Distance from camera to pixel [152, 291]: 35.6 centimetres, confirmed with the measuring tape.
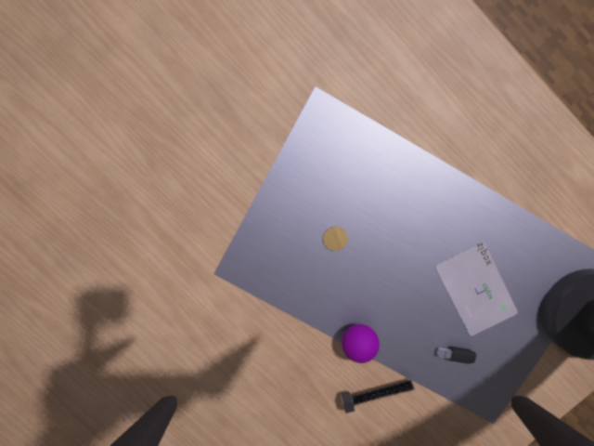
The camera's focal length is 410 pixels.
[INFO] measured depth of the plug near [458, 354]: 35.4 centimetres.
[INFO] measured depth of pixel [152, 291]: 35.6 centimetres.
